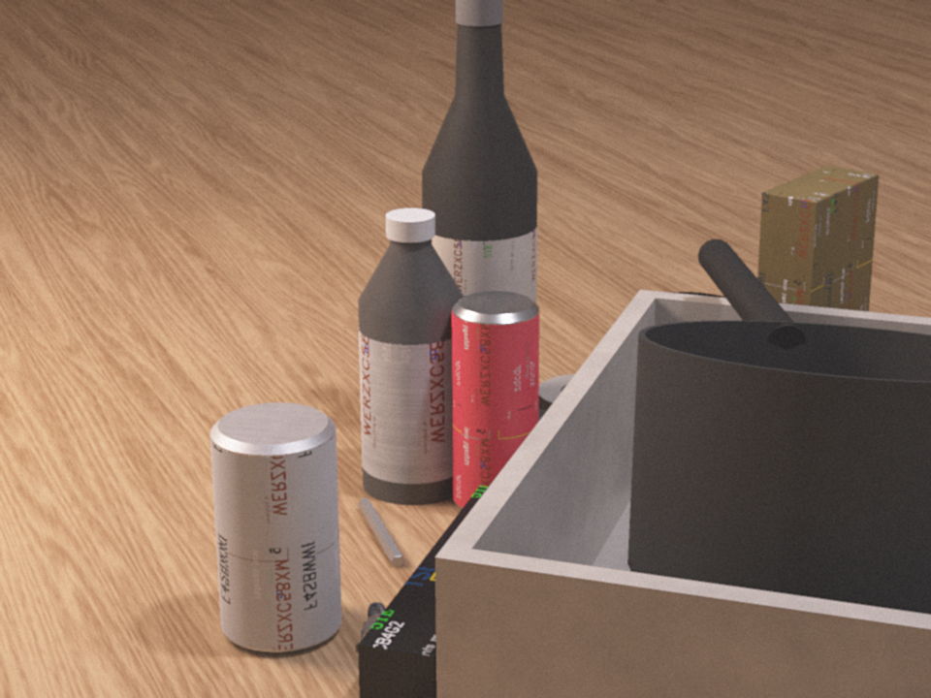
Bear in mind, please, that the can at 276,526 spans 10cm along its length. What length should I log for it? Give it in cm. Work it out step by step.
Physical size = 10.0 cm (from the question)
So the length is 10.0 cm.
